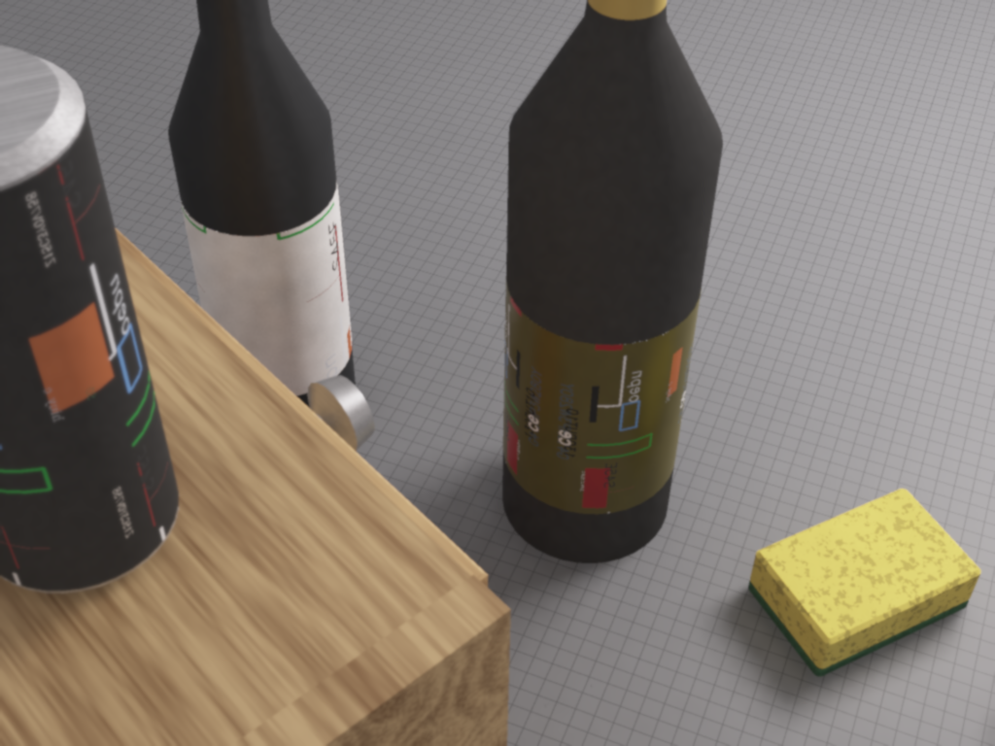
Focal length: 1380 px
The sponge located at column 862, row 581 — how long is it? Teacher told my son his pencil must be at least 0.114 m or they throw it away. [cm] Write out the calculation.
Depth ≈ 67.6 cm
Edge pixels: (772, 621), (949, 537)
Size in pixels = sqrt((949 - 772)^2 + (621 - 537)^2) = 196 px
True size = depth * size in pixels / focal length = 67.6 * 196 / 1380 = 9.6 cm
